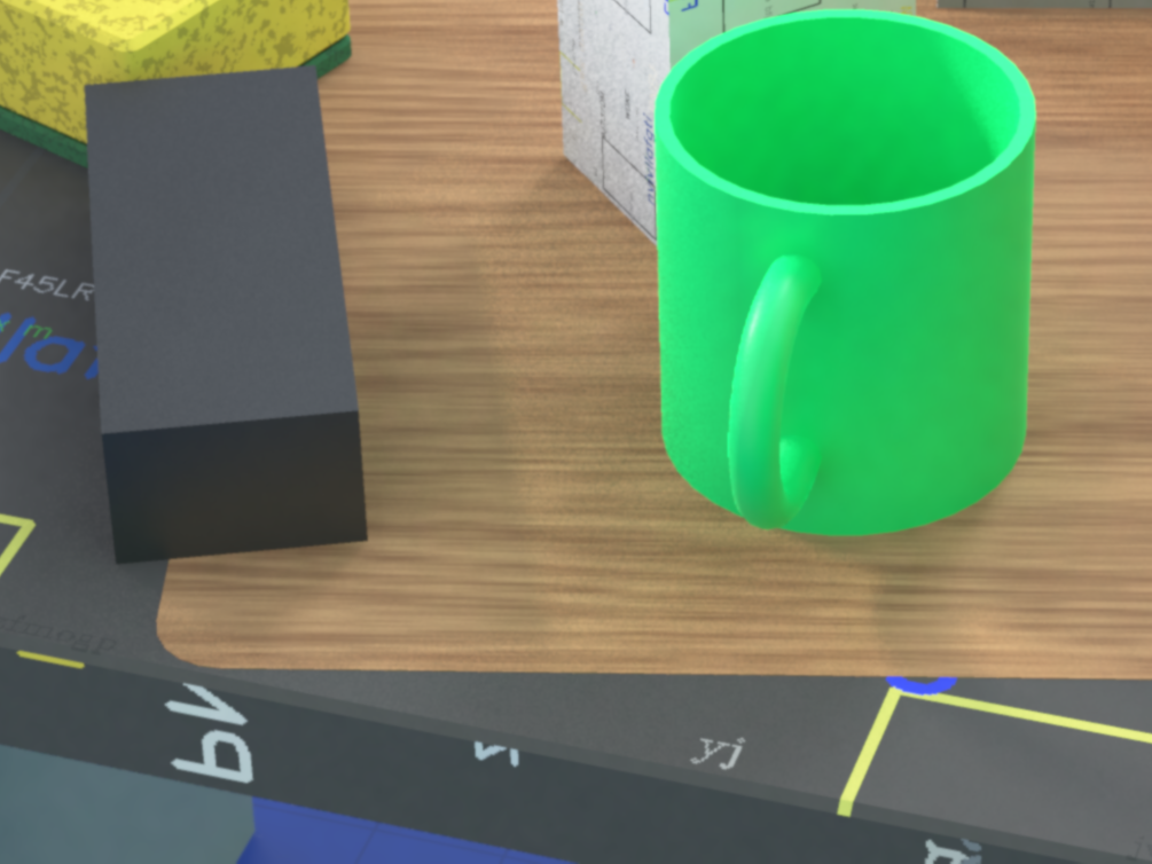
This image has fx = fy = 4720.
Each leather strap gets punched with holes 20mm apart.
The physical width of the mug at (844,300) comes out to 74mm.
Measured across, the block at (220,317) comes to 50mm.
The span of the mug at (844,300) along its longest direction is 107mm.
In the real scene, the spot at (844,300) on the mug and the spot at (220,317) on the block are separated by 132mm, point to point.
